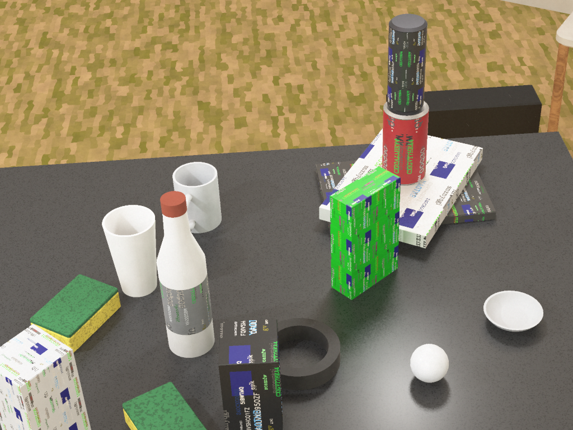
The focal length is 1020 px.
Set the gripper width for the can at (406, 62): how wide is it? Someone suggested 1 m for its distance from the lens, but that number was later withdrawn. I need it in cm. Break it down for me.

Distance ≈ 142.2 cm
Opposite edges: (387, 63), (425, 63)
Size in pixels = 425 − 387 = 38 px
Actual size = distance × size in pixels / focal length = 142.2 × 38 / 1020 = 5.3 cm
